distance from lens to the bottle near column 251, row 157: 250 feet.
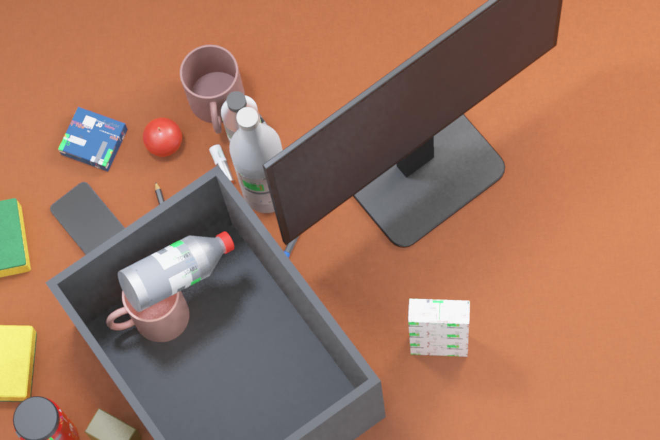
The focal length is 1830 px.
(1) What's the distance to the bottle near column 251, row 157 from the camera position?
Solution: It looks closer to 8.7 feet, so I'd double-check that 250 feet.
